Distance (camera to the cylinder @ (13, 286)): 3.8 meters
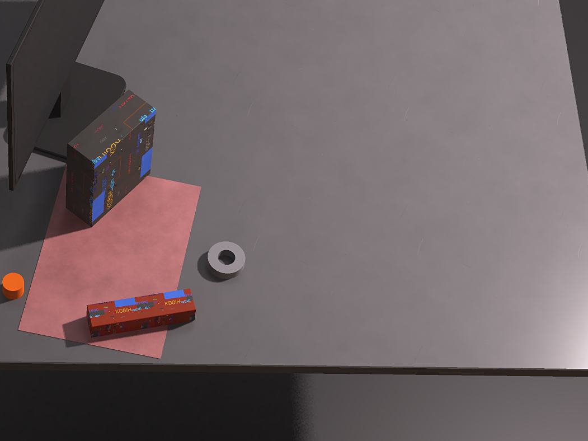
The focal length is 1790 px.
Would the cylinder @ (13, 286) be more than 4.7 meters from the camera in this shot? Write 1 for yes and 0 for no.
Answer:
0
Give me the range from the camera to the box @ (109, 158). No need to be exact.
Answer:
about 3.8 meters
